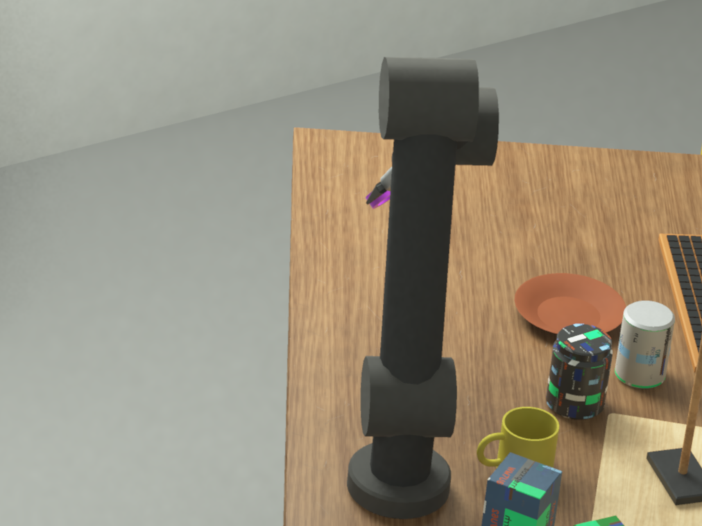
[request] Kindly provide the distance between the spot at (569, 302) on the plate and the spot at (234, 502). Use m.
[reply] ~1.24 m
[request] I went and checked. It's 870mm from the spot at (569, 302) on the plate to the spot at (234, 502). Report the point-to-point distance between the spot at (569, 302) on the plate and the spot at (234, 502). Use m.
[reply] 0.87 m
